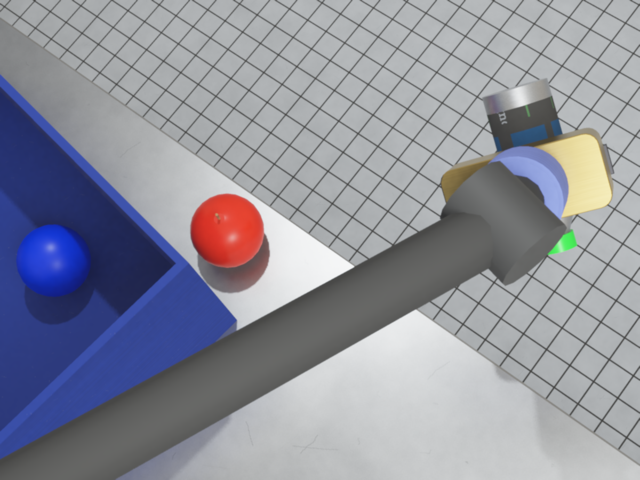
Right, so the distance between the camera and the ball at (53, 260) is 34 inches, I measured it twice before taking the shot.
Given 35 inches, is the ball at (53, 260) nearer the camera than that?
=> Yes
